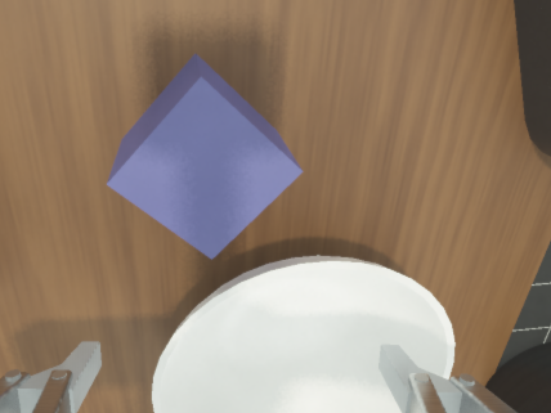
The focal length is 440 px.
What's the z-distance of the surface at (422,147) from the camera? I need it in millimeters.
177
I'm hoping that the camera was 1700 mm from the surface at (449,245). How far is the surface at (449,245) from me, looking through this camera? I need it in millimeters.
202
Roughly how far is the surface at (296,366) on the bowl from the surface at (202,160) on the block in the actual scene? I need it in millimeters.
133
